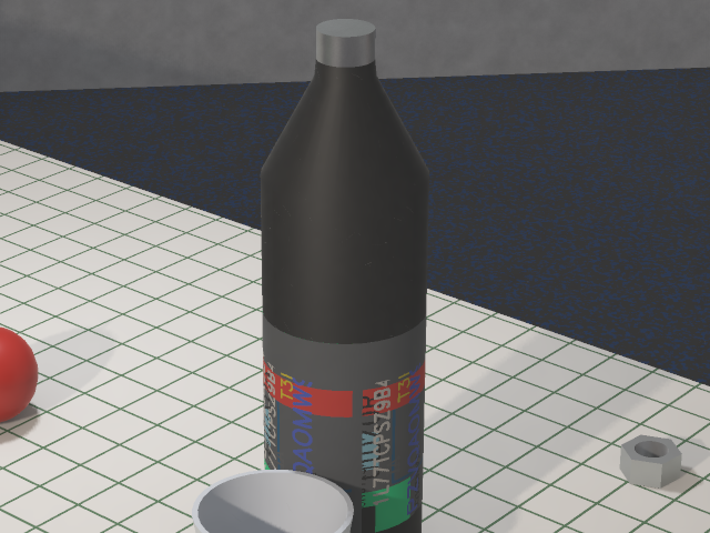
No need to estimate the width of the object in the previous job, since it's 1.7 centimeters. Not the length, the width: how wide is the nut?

3.6 centimeters

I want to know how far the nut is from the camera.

123.7 centimeters

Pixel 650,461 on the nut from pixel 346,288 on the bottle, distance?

27.7 centimeters

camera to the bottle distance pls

105.5 centimeters

